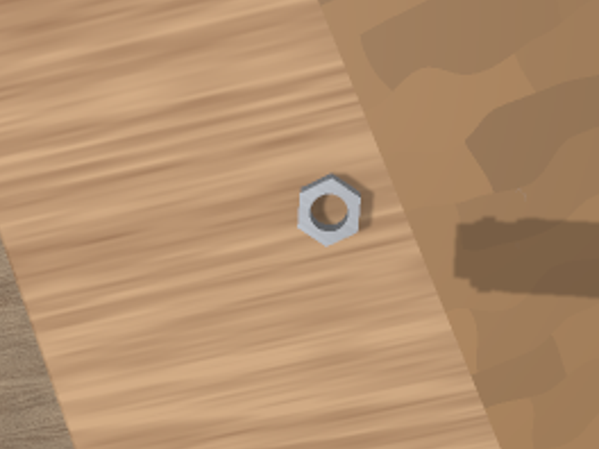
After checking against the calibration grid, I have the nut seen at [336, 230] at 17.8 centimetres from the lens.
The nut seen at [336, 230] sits 17.8 centimetres from the camera.
